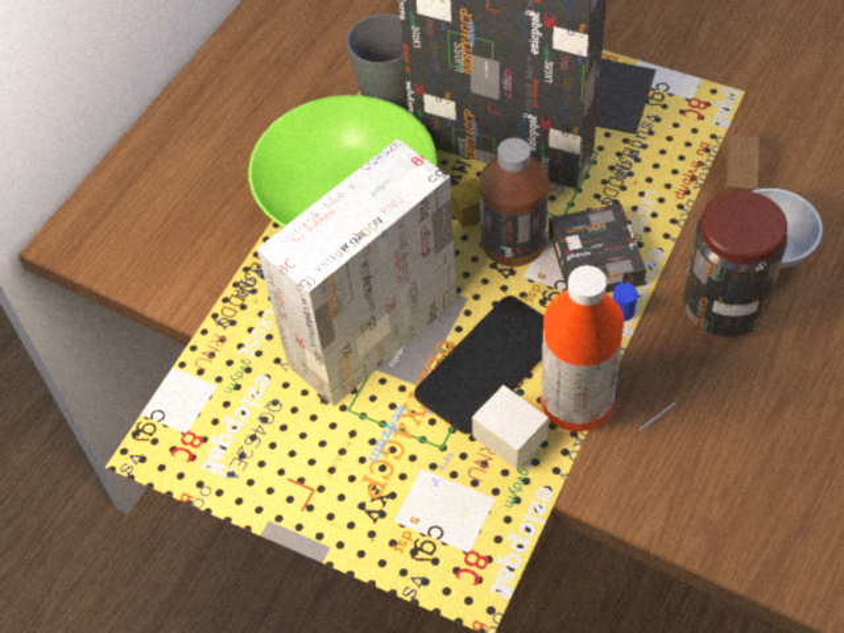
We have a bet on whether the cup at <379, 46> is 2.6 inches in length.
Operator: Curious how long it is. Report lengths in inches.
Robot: around 3.4 inches
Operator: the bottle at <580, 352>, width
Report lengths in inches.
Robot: I'd say 2.5 inches.
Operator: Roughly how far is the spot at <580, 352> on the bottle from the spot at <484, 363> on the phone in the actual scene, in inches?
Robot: It comes to 6.5 inches.
